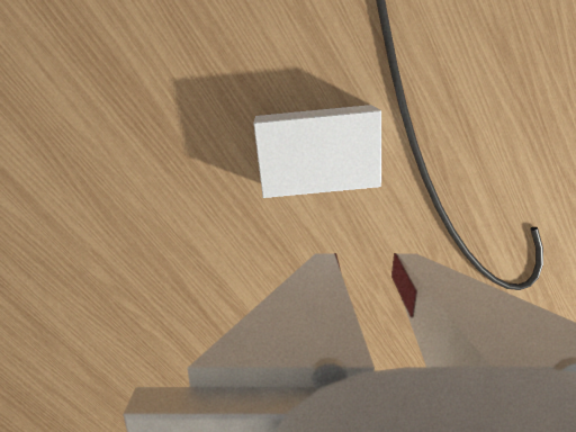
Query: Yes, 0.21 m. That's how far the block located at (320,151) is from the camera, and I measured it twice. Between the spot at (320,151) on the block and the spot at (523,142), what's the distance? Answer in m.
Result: 0.13 m
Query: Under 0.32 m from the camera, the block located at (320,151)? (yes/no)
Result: yes
